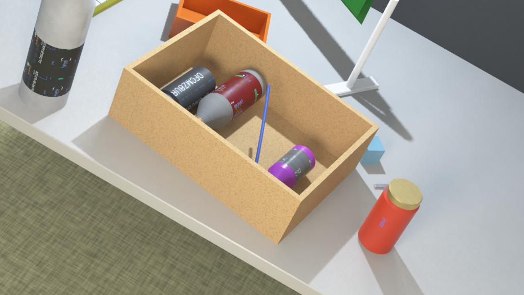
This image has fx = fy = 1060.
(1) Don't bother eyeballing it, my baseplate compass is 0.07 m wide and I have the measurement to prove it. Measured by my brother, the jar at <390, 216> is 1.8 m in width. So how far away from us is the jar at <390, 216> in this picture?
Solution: Approximately 1.89 m
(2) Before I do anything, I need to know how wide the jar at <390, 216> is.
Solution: It looks closer to 0.07 m, so I'd double-check that 1.8 m.
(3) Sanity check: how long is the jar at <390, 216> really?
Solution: Approximately 0.15 m
